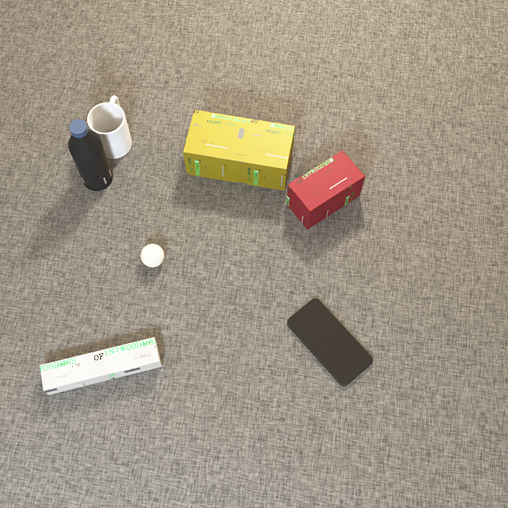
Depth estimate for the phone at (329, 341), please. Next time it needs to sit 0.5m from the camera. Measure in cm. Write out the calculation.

Actual span ≈ 7.3 cm
Edges: (314, 355), (344, 328)
Span in the image = √((344 − 314)² + (355 − 328)²) = 40 px
Focal length ≈ 760 px
Depth = focal length × actual span ÷ span in the image = 760 × 7.3 ÷ 40 = 138.7 cm
